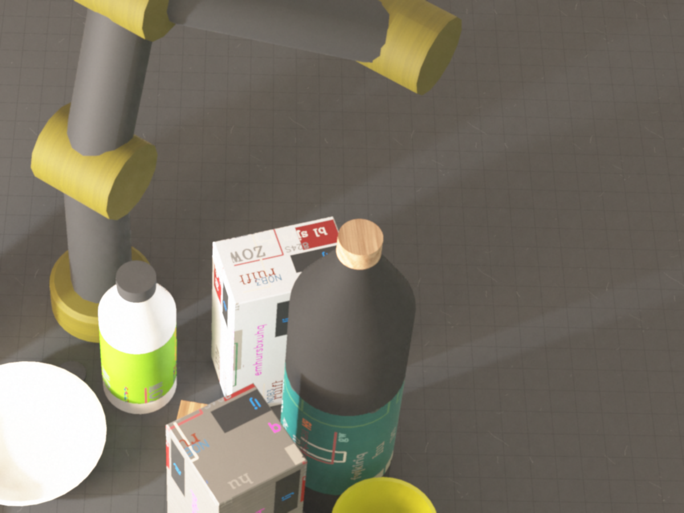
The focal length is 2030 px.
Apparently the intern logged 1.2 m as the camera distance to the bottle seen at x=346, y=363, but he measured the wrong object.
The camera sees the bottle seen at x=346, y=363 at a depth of 1.4 m.
